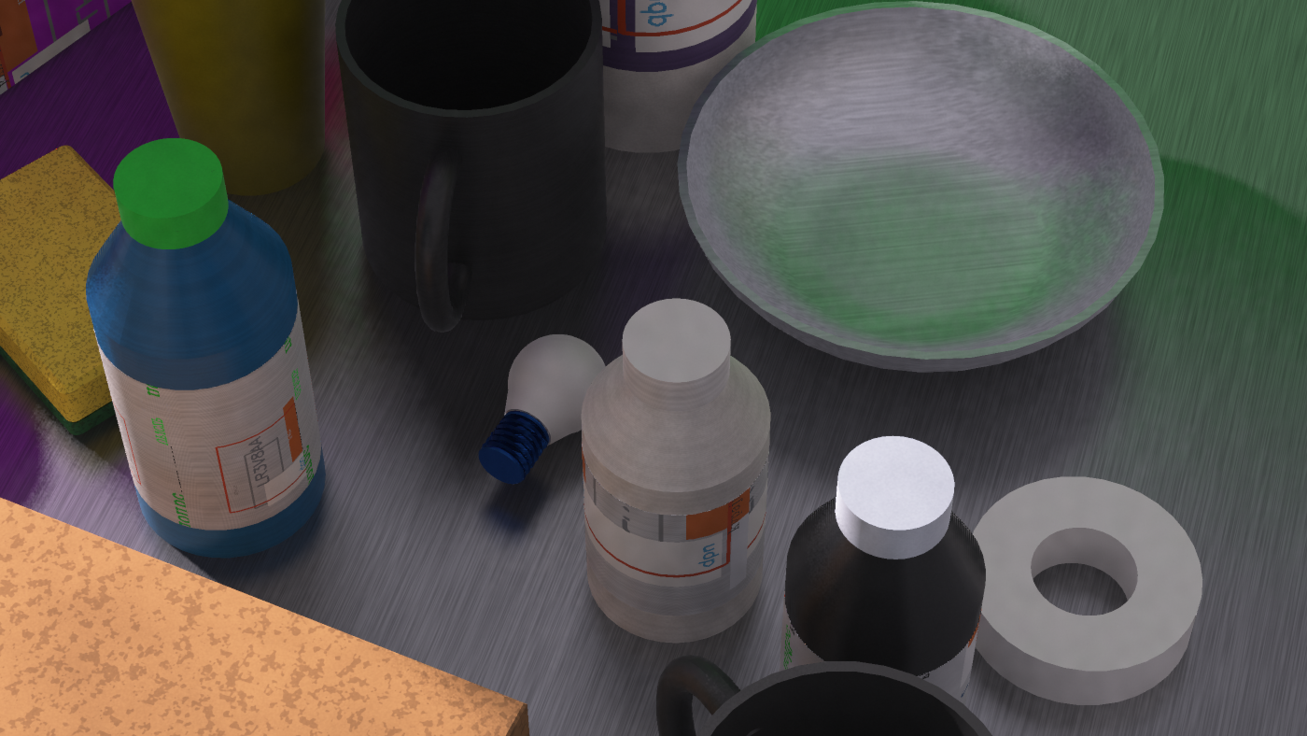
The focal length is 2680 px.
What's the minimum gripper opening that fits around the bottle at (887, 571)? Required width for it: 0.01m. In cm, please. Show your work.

Distance from the camera ≈ 71.6 cm
Edges: (790, 546), (985, 579)
Apparent size = √((985 - 790)² + (579 - 546)²) = 198 px
Physical size = distance from the camera · apparent size / focal length = 71.6 · 198 / 2680 = 5.3 cm
